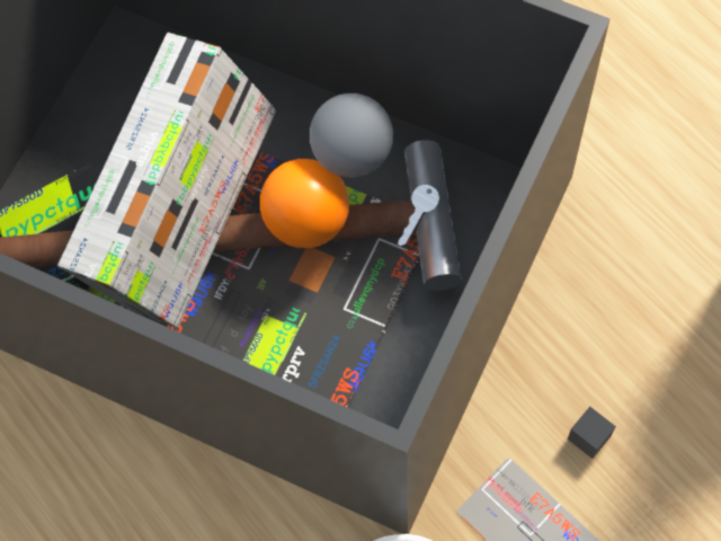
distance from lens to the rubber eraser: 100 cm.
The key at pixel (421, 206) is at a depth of 101 cm.
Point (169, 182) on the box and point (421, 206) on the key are 20 cm apart.
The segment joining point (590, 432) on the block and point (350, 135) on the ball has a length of 26 cm.
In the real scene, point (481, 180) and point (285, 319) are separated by 19 cm, point to point.
